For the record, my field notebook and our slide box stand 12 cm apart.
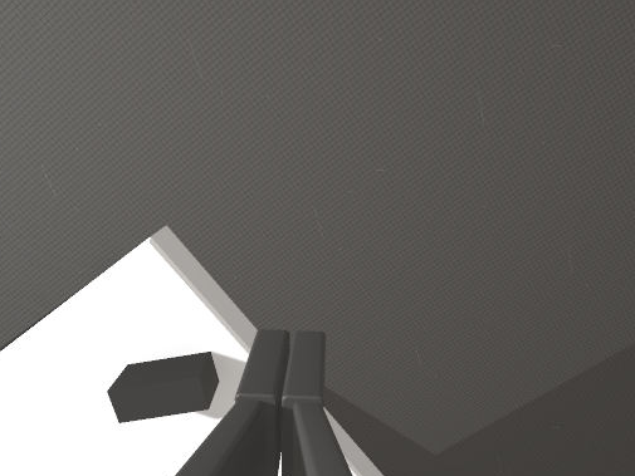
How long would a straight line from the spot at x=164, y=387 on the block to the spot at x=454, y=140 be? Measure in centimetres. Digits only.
74
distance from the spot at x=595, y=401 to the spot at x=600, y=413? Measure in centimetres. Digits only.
4
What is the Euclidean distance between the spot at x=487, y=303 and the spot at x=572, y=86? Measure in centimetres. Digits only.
45.6
